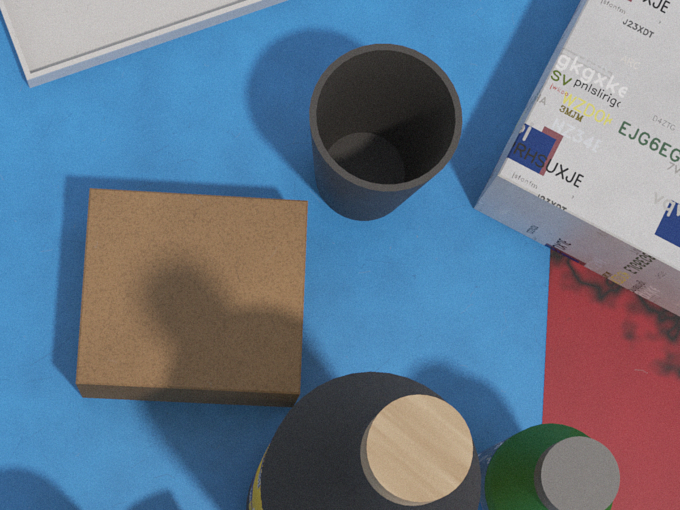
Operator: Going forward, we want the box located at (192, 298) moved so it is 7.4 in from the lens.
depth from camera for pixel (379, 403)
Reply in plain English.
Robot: Pixel (379, 403) has a depth from the camera of 21 in.
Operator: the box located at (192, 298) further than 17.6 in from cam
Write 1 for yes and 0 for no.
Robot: 1
